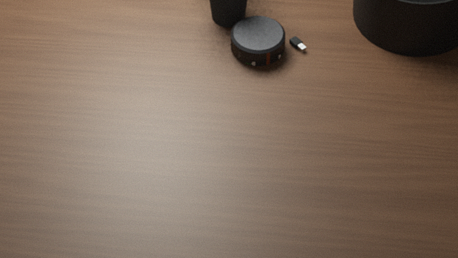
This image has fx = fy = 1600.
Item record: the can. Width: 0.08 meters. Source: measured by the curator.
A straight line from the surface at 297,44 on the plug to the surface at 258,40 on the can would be 0.07 meters long.
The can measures 0.08 meters across.
